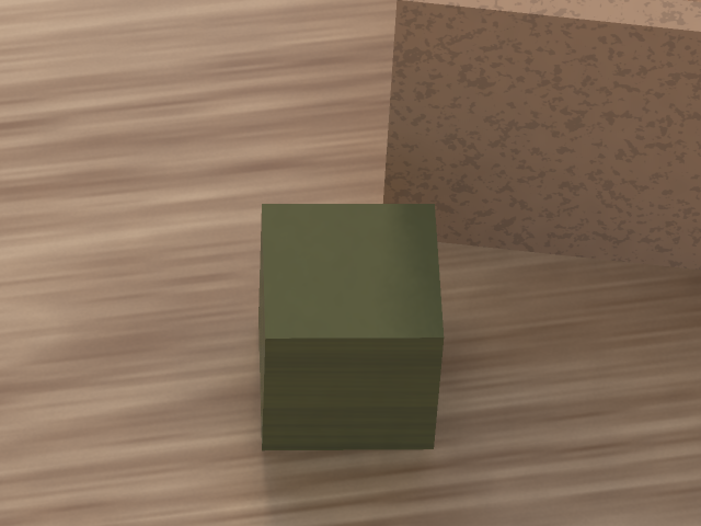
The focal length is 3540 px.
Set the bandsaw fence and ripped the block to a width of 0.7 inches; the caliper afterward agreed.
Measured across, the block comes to 0.7 inches.
